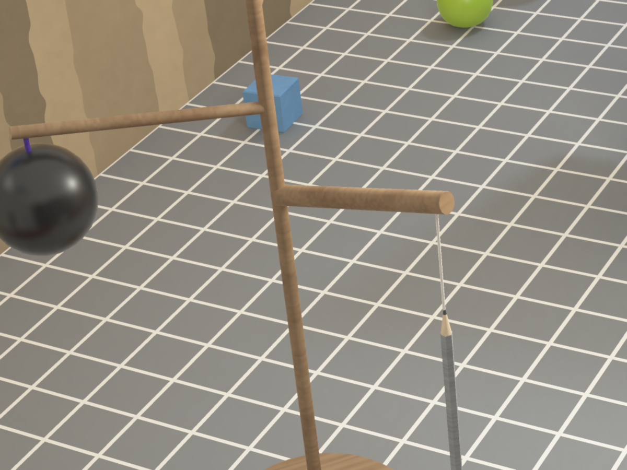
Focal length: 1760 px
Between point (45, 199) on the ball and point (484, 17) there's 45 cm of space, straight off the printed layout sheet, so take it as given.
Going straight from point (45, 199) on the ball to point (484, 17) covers 45 cm.
